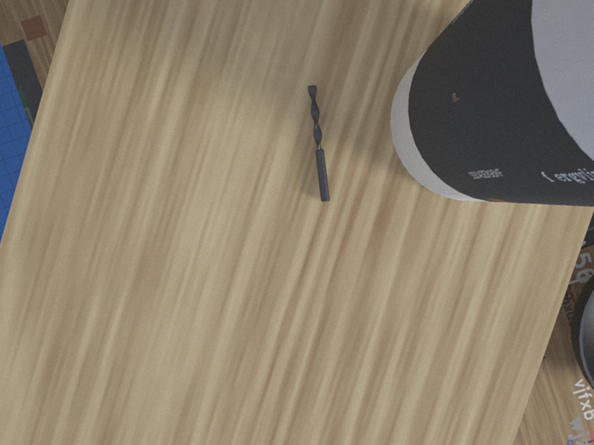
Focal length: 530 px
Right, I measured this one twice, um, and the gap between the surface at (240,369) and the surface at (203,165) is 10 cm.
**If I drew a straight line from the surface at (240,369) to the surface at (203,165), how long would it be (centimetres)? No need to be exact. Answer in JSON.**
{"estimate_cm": 10}

